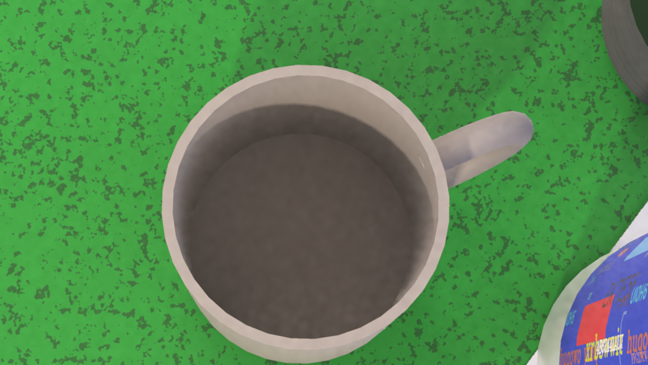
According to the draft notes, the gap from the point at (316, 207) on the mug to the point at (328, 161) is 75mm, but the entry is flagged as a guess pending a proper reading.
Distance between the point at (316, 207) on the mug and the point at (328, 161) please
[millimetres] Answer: 16
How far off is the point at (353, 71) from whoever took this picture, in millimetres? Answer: 512
